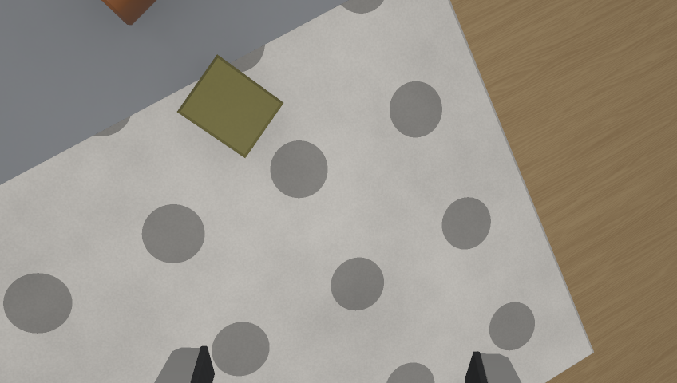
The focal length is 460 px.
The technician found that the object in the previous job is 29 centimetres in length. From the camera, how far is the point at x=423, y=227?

20 centimetres

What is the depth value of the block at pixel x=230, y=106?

16 centimetres

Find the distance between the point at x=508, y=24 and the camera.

88 centimetres

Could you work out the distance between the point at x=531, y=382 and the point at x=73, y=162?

22 centimetres

